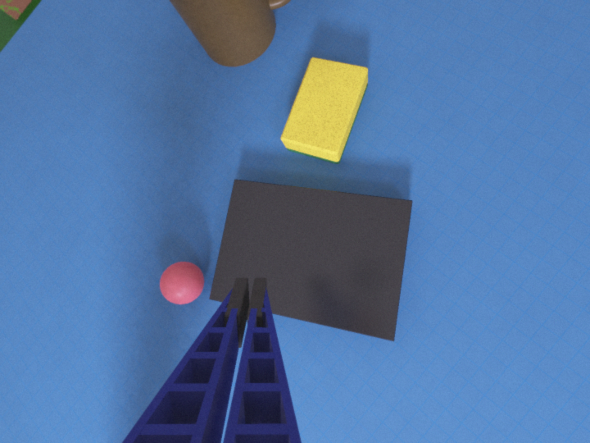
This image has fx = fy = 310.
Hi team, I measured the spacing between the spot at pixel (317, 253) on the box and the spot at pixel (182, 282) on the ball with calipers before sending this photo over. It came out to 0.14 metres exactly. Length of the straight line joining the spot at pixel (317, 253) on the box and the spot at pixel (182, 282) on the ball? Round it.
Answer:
0.14 metres
